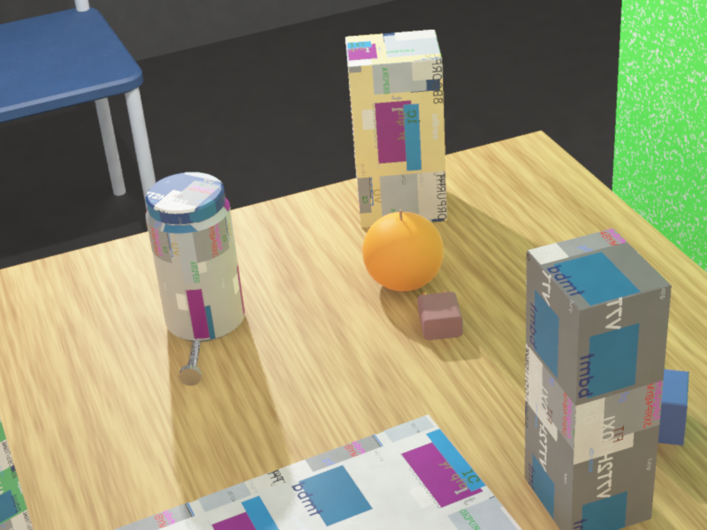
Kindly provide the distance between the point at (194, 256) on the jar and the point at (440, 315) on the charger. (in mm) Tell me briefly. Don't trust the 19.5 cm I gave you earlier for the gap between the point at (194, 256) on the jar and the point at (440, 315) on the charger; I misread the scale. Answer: Roughly 219mm in a straight line.
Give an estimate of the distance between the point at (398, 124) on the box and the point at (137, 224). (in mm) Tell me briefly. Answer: It's about 1725mm.
